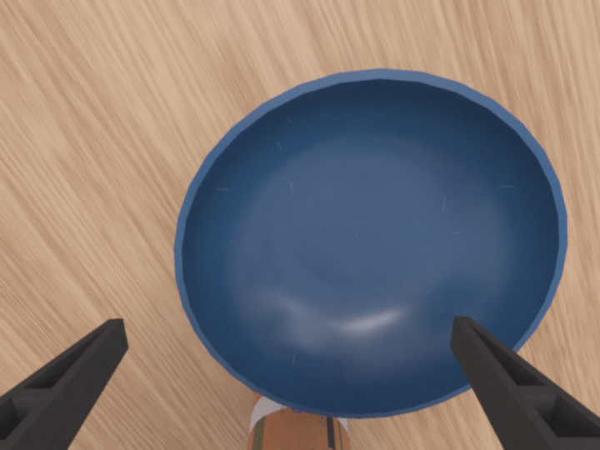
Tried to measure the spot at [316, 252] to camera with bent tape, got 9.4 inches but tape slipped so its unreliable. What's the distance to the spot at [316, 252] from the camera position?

7.2 inches.

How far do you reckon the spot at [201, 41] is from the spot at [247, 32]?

0.8 inches.

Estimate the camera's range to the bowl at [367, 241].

7.1 inches.

